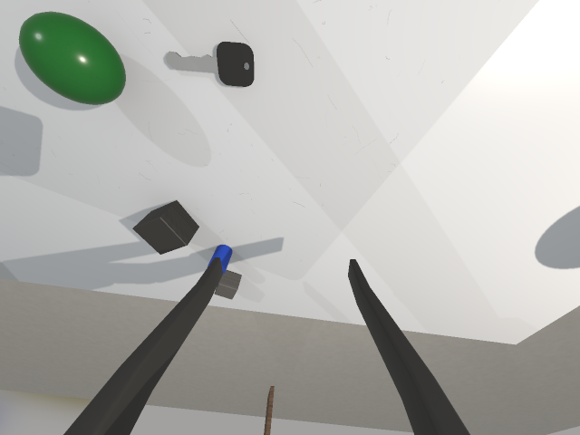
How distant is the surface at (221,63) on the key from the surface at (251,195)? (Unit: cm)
About 9.7 cm.
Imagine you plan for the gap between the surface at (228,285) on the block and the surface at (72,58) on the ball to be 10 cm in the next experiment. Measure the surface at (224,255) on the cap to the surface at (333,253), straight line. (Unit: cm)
Close to 11.6 cm.
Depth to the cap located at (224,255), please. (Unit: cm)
I'd say 21.7 cm.
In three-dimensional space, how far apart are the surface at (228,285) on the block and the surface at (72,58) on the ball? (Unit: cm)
About 20.8 cm apart.
